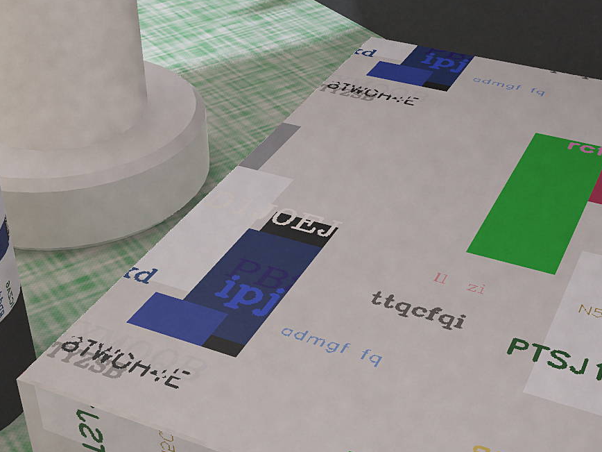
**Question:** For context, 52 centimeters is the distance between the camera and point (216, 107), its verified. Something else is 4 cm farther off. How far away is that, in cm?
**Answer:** 56 cm

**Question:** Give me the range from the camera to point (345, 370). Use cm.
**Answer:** 26.5 cm

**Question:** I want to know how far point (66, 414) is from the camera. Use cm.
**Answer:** 26.4 cm

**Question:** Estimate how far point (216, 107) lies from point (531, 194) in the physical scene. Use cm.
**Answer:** 22.8 cm

